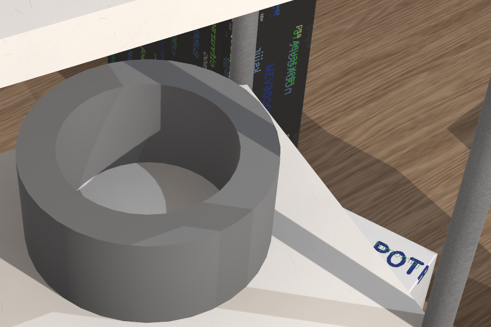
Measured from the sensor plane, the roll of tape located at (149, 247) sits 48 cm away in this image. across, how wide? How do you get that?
Distance from the camera = 48.0 cm, as given
Edges: (19, 191), (276, 191)
Size in pixels = 276 − 19 = 257 px
Focal length ≈ 1200 px
Actual size = distance from the camera × size in pixels / focal length = 48.0 × 257 / 1200 = 10.3 cm
